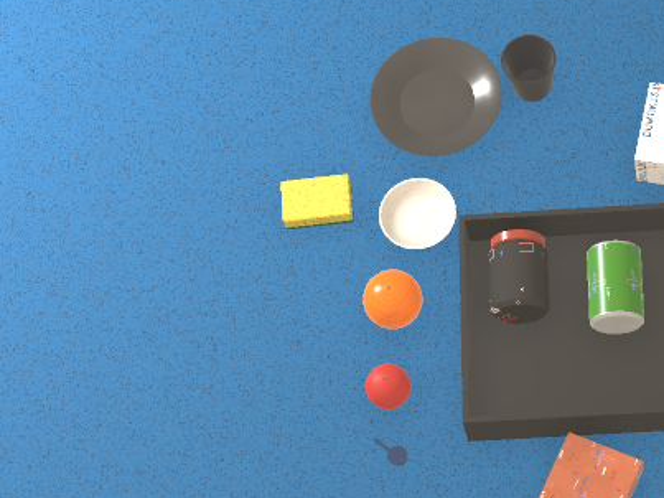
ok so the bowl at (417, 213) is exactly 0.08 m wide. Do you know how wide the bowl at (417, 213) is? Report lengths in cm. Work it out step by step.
Physical size ≈ 8.0 cm (from the question)
There's nothing to calculate: the width is 8.0 cm.
